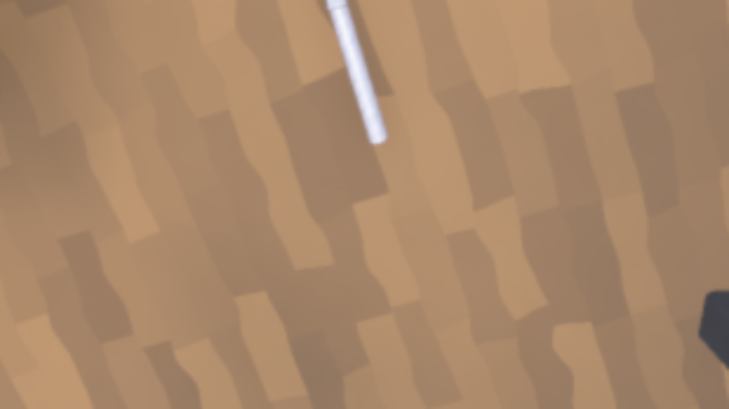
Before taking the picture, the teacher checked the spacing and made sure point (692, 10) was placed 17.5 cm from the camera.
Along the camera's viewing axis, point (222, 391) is 19.9 cm out.
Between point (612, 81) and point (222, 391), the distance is 10 cm.
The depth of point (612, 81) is 17.9 cm.
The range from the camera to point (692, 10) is 17.5 cm.
